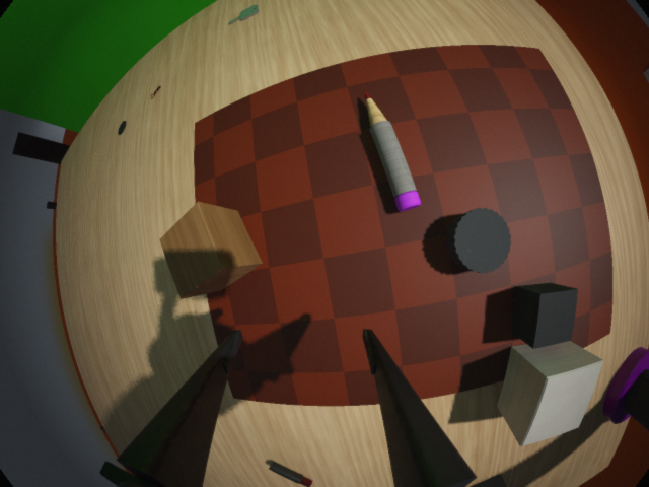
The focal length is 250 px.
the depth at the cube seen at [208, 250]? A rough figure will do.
6 inches
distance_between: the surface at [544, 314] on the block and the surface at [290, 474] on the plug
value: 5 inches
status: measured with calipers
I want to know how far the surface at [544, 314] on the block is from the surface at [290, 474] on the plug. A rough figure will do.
5 inches
